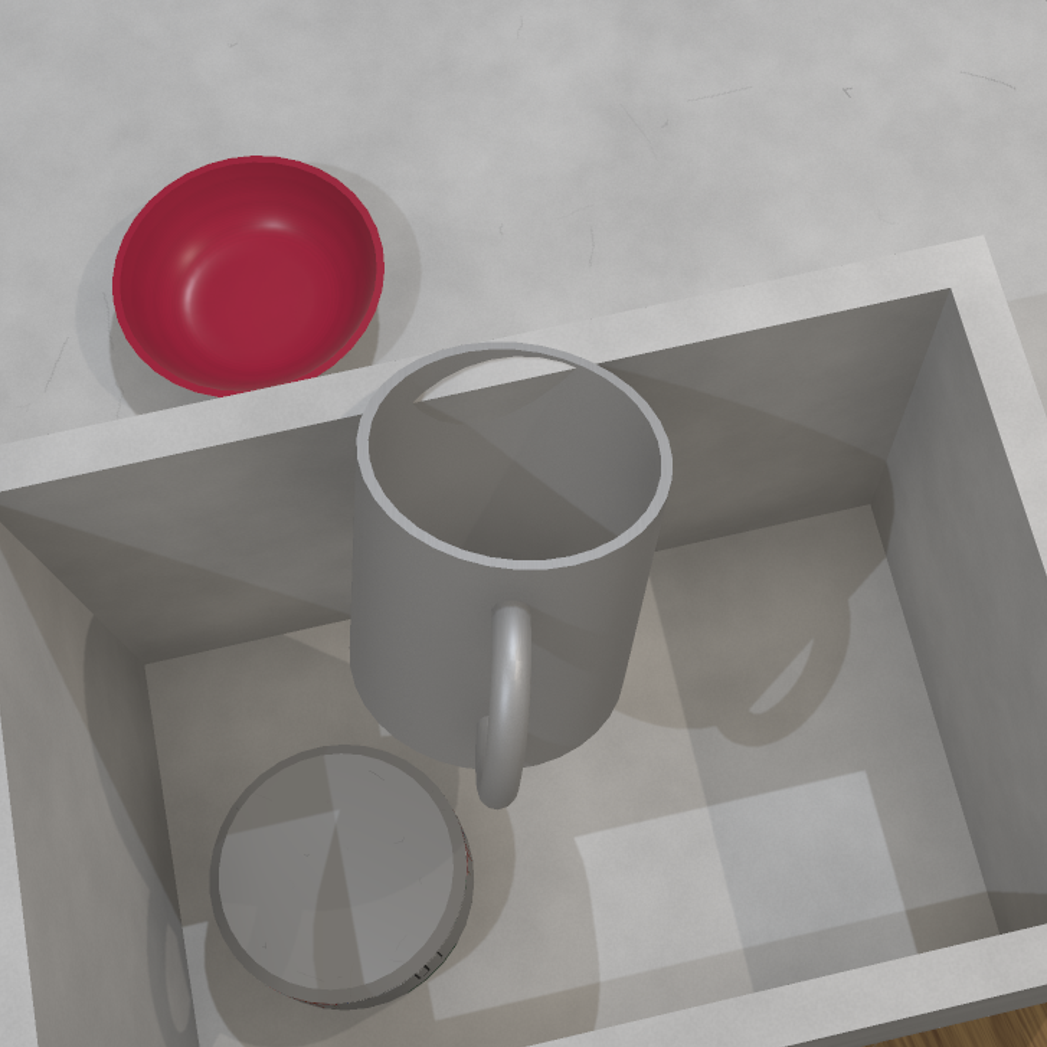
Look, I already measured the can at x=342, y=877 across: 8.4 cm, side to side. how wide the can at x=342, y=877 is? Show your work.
Actual size = 8.4 cm (from the question)
So the width is 8.4 cm.
